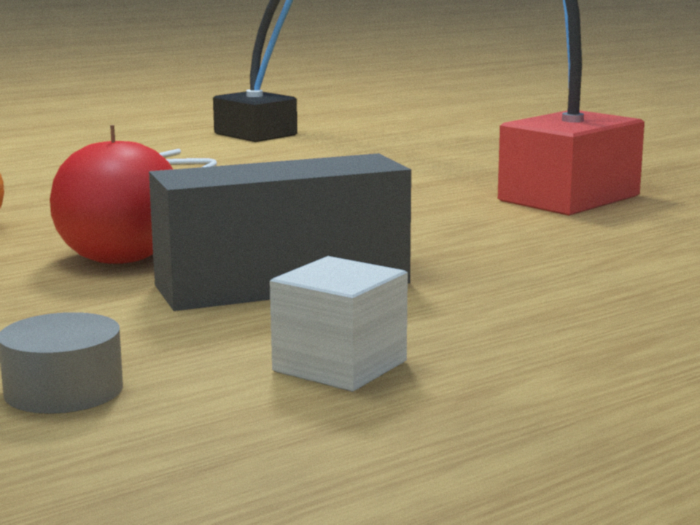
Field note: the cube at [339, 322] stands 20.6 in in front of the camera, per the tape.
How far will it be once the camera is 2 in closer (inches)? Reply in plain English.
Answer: Going by the figure you gave, it's 18.6 in.
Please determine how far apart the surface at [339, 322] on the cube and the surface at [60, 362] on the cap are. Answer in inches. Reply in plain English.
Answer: It comes to 4.7 in.
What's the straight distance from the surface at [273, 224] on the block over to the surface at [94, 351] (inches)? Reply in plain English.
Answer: 6.3 in
